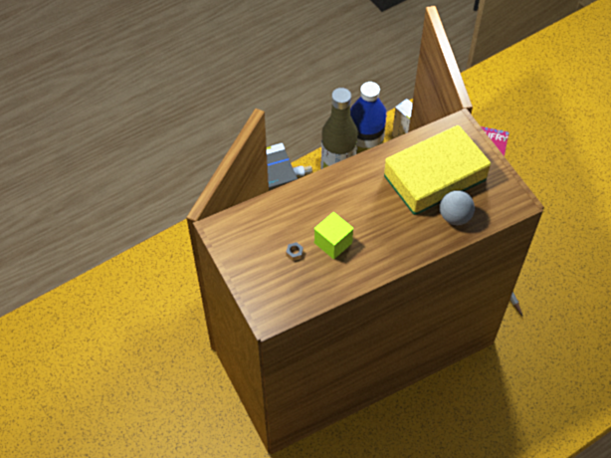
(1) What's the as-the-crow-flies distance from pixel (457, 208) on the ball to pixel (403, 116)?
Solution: That's roughly 558 mm.
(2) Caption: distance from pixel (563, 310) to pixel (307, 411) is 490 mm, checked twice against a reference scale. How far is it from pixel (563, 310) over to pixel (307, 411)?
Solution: It comes to 490 mm.
